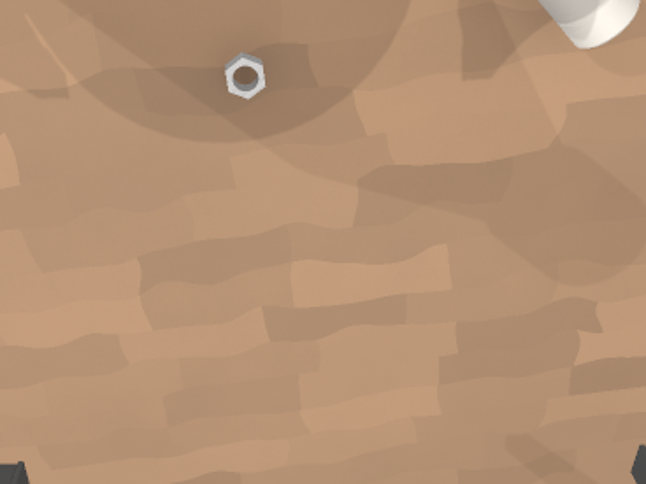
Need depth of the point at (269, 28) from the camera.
The z-distance from the camera to the point at (269, 28) is 207 millimeters.
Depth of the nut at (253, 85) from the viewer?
Seen from the camera, the nut at (253, 85) lies at a depth of 211 millimeters.
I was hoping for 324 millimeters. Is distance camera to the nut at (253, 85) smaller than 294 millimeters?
Yep
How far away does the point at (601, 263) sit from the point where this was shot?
The distance between the lens and the point at (601, 263) is 257 millimeters.
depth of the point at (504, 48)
The distance between the lens and the point at (504, 48) is 217 millimeters.
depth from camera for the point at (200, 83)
The z-distance from the camera to the point at (200, 83) is 212 millimeters.
